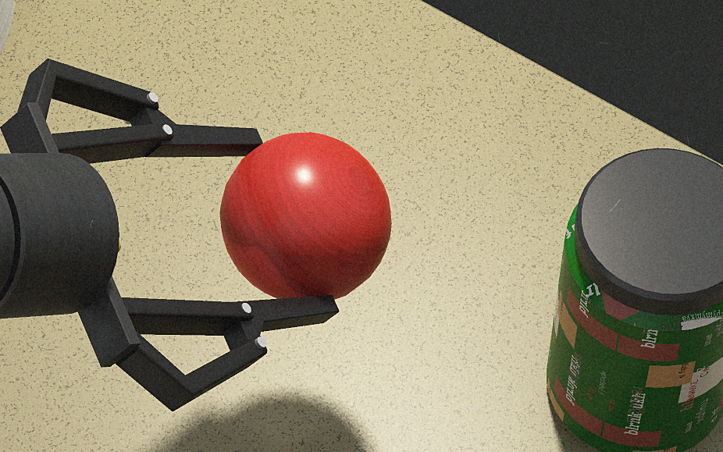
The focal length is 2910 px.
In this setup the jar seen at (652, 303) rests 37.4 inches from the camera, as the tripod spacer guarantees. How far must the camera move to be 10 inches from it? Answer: 27.4 inches
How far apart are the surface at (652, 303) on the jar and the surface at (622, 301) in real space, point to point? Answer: 0.4 inches
